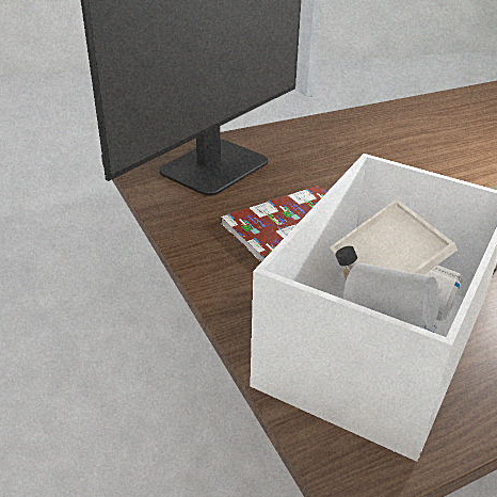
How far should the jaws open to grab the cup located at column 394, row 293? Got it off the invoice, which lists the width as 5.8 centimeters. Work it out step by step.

Real size ≈ 5.8 cm, as given
There's nothing to calculate: the width is 5.8 cm.
